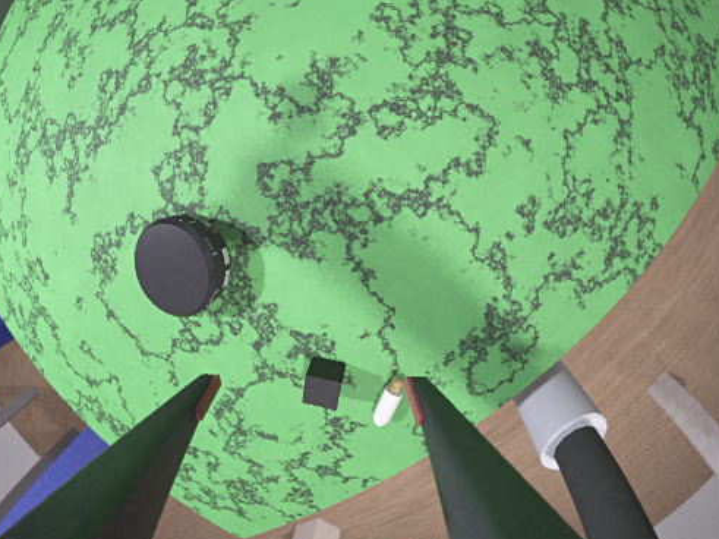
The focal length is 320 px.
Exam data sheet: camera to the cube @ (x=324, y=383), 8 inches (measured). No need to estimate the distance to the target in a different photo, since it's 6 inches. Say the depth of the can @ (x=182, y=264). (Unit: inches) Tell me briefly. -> That's 7 inches.
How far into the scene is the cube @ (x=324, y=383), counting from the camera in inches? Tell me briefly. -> The depth is 8 inches.
